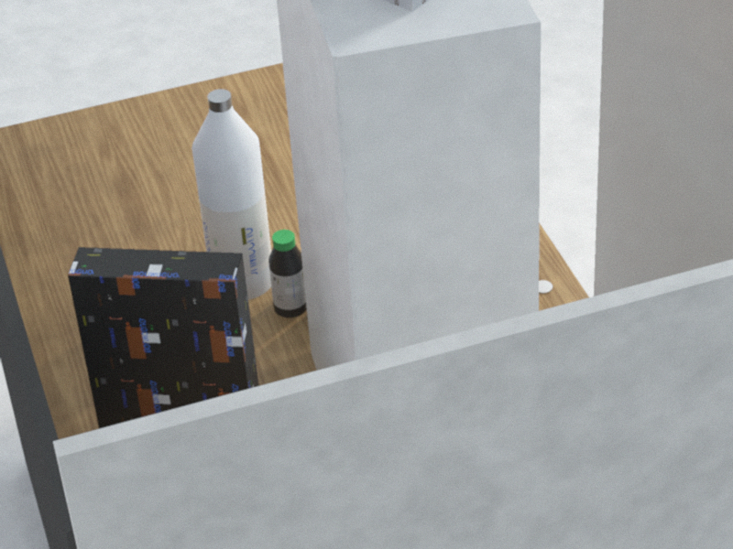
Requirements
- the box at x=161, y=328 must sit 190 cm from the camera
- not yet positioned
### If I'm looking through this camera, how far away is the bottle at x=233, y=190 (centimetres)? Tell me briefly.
It's about 245 cm away.

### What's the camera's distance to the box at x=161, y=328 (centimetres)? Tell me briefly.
Around 220 cm.

